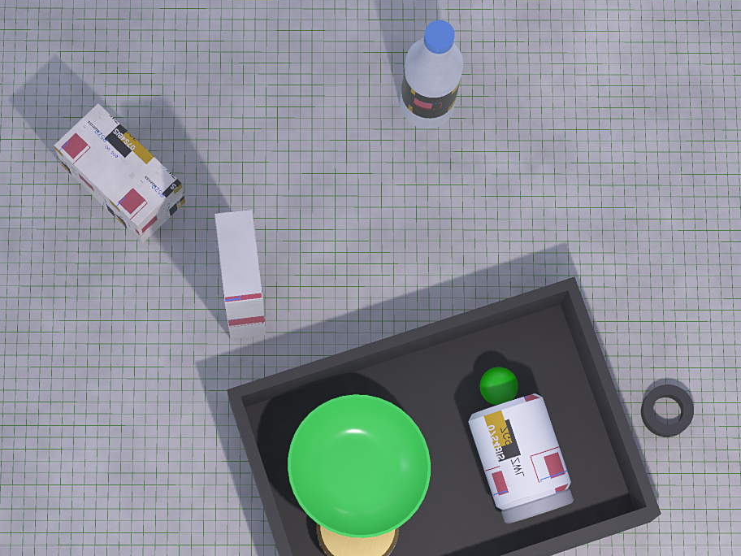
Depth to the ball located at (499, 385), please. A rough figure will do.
About 234 cm.
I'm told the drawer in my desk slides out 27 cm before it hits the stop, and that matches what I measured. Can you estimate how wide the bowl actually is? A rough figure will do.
About 15 cm.
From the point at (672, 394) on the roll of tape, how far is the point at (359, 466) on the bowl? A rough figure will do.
About 34 cm.
